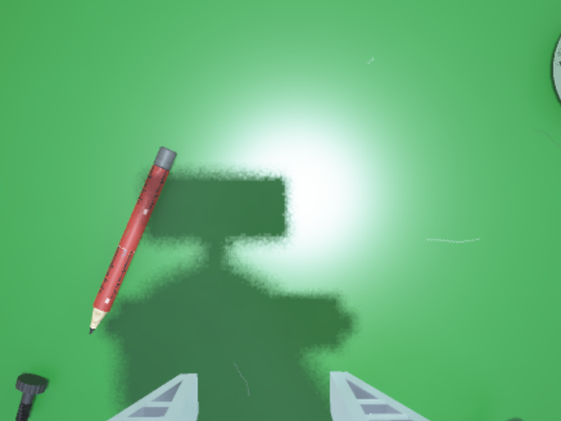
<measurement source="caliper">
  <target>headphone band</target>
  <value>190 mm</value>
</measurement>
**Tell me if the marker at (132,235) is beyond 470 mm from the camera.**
no

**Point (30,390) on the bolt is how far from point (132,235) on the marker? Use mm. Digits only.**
119

